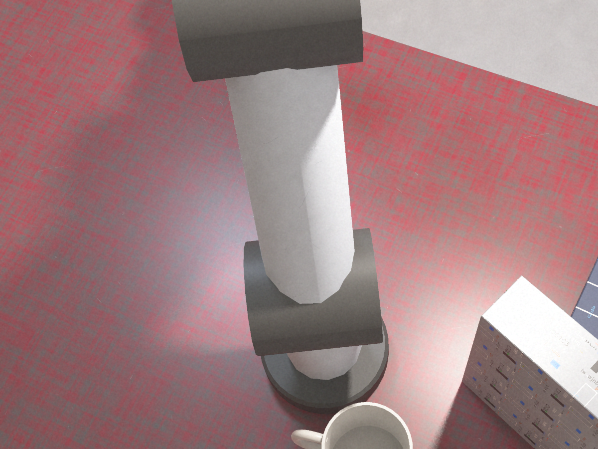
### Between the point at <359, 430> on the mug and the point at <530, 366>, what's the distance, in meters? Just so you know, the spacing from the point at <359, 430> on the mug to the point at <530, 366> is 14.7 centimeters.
0.147m

